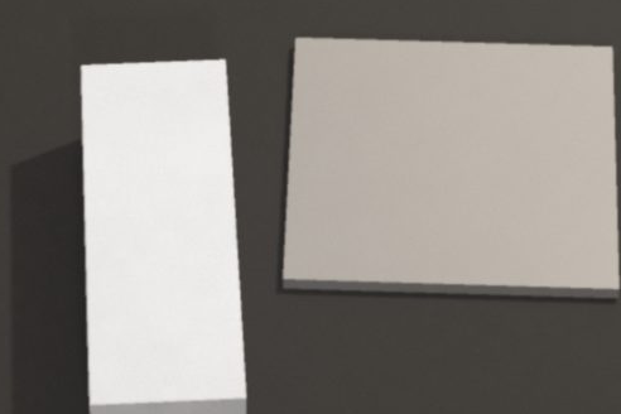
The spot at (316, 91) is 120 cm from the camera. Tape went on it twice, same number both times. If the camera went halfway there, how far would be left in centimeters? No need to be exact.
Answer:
60 cm
